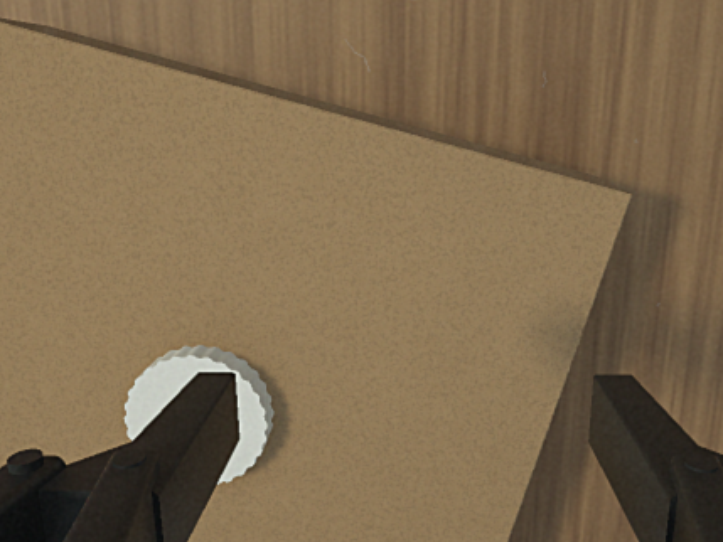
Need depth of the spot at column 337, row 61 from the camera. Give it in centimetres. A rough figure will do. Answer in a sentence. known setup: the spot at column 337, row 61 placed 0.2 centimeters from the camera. Roughly 30 centimeters. The 0.2 centimeters figure must have the wrong number or unit.
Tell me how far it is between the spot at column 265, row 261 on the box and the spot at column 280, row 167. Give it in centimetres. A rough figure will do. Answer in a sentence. That's roughly 4 centimeters.
